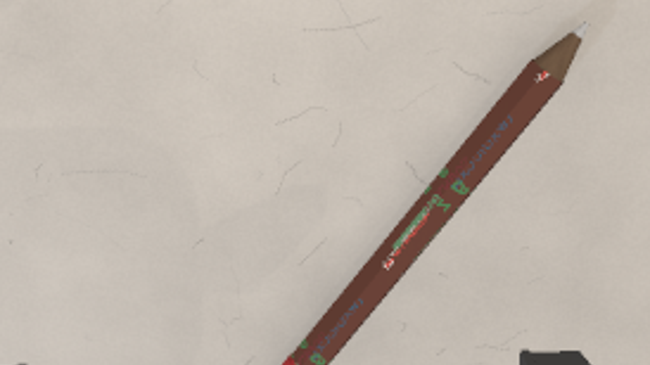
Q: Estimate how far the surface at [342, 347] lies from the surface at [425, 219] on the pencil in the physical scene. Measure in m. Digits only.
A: 0.039
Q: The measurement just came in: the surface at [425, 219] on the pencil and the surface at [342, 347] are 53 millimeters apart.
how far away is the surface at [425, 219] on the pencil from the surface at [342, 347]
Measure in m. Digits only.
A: 0.053
